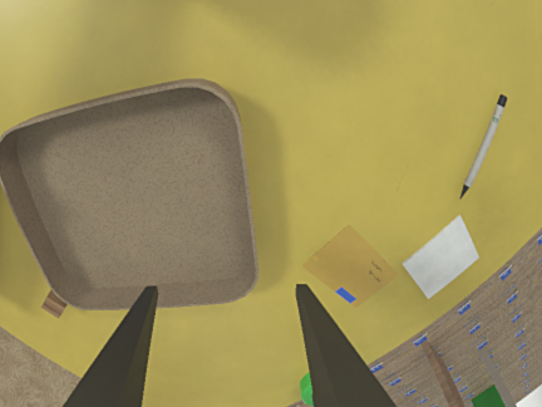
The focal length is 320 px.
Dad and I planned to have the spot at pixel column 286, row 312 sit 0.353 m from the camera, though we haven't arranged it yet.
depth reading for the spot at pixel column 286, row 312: 0.298 m.
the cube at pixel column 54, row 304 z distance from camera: 0.242 m.
